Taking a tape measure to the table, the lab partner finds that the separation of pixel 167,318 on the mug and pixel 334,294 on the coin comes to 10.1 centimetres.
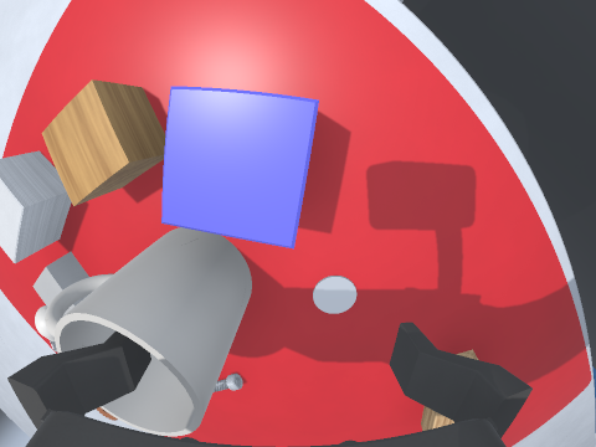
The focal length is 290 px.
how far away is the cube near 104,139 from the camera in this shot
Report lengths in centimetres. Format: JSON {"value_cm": 10.3}
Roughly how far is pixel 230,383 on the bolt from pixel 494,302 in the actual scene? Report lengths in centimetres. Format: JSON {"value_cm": 19.2}
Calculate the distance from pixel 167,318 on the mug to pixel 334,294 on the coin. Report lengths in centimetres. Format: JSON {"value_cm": 10.1}
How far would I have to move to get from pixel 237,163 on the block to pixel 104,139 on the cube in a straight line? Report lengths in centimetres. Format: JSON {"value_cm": 6.4}
